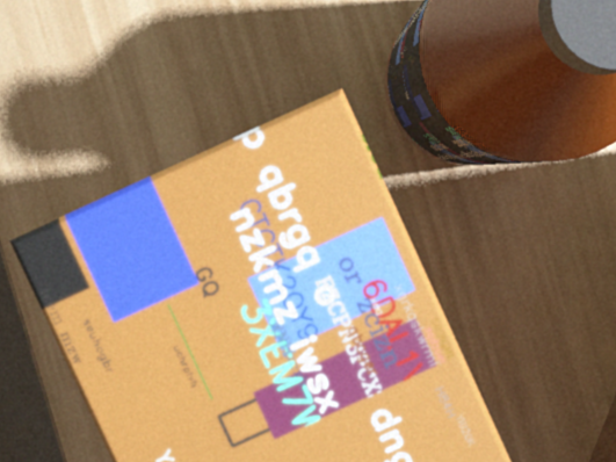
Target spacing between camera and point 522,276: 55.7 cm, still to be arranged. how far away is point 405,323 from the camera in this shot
It's roughly 15.5 cm from the lens.
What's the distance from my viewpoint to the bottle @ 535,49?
Its depth is about 26.1 cm.
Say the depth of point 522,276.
That's 44.4 cm.
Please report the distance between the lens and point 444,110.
Estimated at 30.9 cm.
